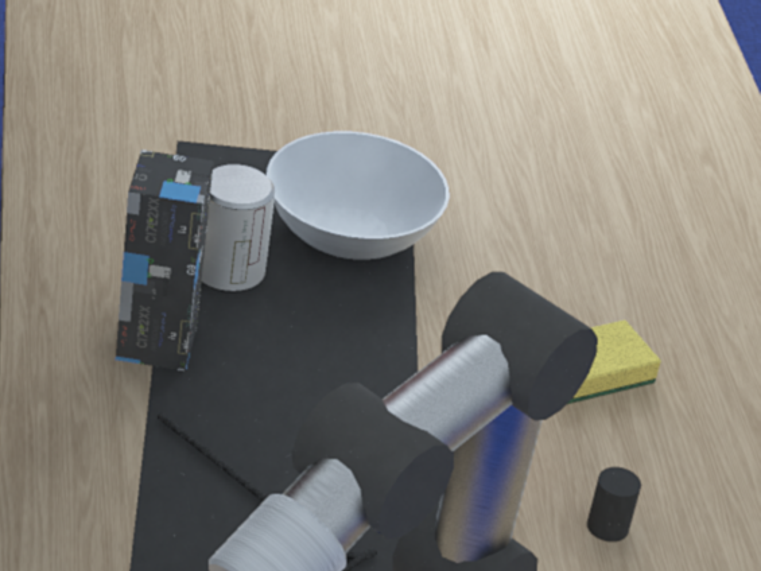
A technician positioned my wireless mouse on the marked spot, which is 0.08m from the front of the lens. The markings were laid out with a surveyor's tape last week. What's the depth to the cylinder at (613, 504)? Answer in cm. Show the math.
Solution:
Real span ~ 6.9 cm
Opposite edges: (604, 540), (623, 467)
Apparent span = sqrt((623 - 604)**2 + (540 - 467)**2) = 75 px
Focal length ~ 2260 px
Distance from the camera = focal length * real span / apparent span = 2260 * 6.9 / 75 = 207.9 cm
